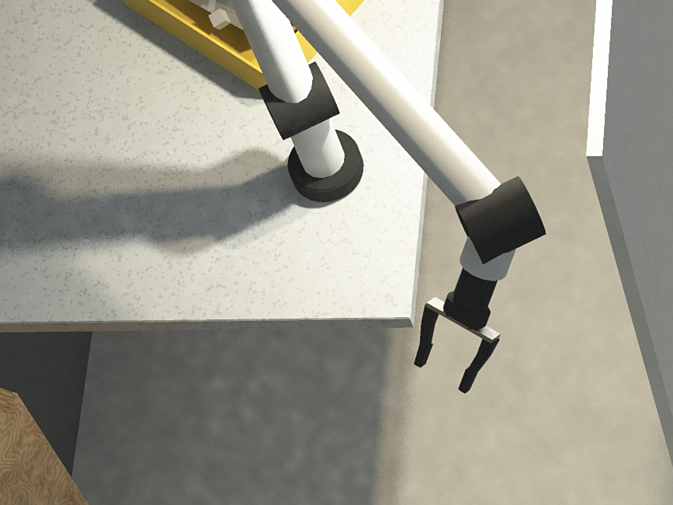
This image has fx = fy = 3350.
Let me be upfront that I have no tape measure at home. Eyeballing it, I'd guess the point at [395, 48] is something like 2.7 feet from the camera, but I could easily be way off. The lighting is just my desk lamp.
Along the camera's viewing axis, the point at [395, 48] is 16 feet out.
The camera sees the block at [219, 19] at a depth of 16 feet.
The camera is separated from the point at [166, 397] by 18.1 feet.
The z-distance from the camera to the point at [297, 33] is 15.8 feet.
